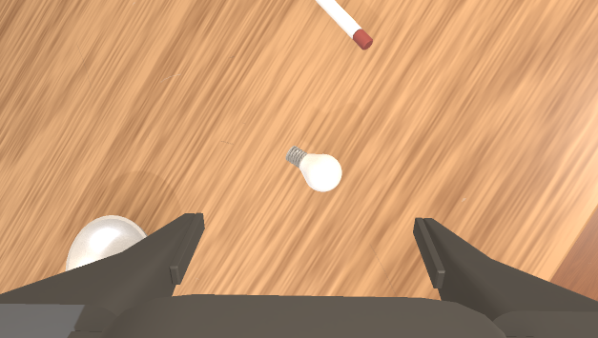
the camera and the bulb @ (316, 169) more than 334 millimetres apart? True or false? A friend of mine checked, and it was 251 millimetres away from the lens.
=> False
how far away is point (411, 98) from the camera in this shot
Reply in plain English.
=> The range from the camera to point (411, 98) is 260 millimetres.
